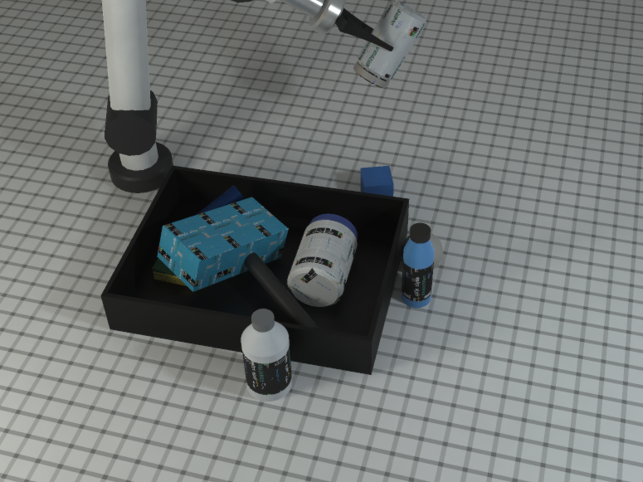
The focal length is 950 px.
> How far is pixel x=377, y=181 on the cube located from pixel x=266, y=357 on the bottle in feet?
1.5 ft.
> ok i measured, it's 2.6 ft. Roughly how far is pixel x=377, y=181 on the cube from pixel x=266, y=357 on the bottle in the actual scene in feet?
2.6 ft.
